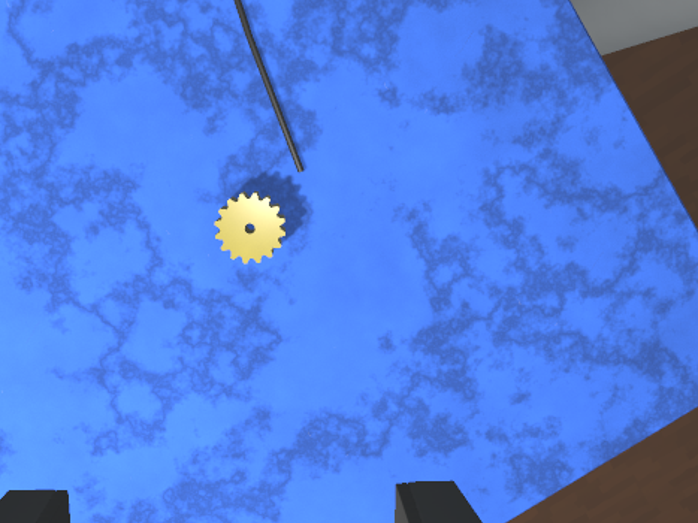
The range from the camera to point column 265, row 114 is 0.4 m.
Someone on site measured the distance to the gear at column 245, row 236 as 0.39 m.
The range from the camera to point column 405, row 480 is 0.45 m.
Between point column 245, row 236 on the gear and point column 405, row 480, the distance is 0.2 m.
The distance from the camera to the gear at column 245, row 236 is 0.39 m.
